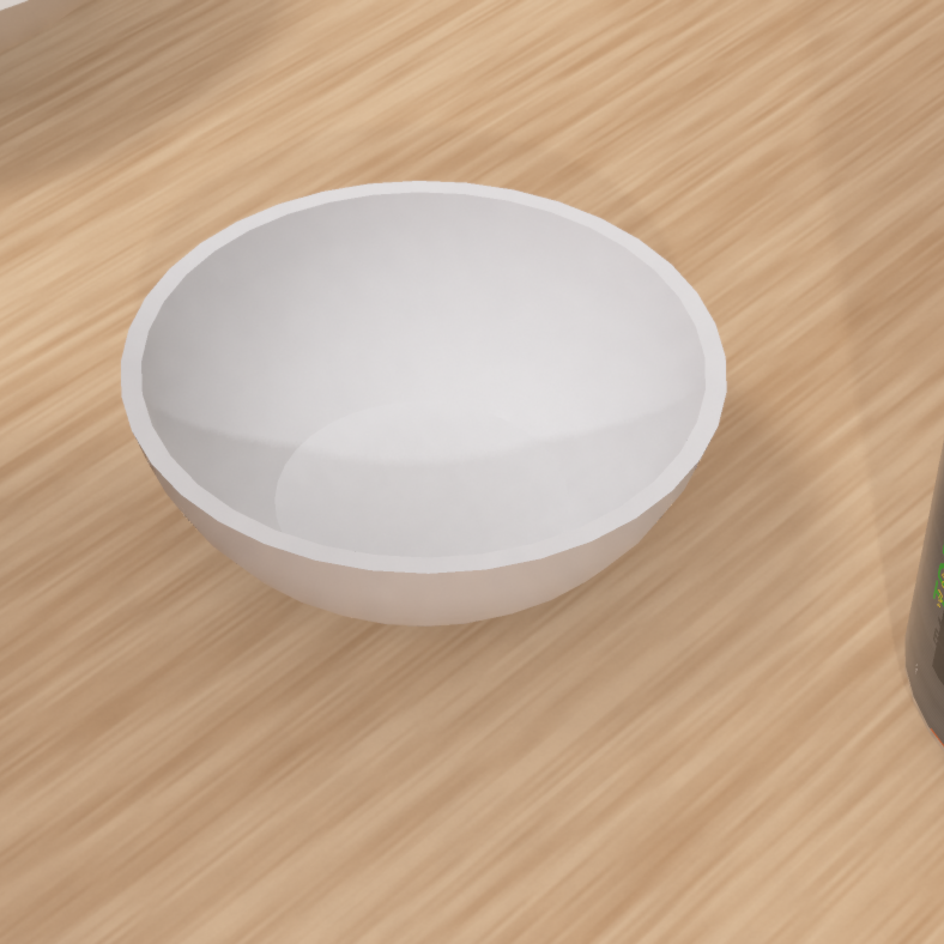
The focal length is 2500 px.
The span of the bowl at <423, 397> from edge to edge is 3.4 inches.
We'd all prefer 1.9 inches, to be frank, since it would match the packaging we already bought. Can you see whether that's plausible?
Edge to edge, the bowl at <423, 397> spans 3.4 inches.
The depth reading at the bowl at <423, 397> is 15.7 inches.
